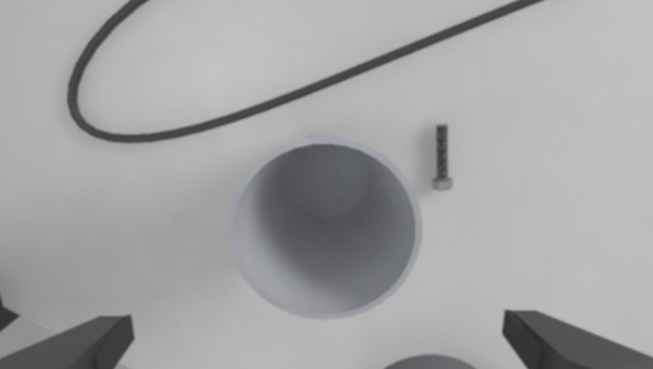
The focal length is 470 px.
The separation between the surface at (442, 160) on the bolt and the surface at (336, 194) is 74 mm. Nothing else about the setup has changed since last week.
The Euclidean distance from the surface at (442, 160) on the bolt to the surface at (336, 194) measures 74 mm.
